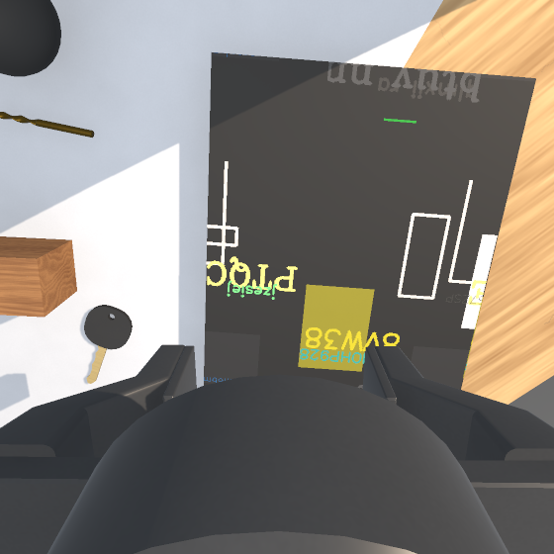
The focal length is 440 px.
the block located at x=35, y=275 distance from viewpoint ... 215 mm
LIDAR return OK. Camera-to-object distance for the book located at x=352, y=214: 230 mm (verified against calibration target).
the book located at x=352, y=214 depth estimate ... 230 mm
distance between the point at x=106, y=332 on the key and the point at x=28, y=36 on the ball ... 158 mm
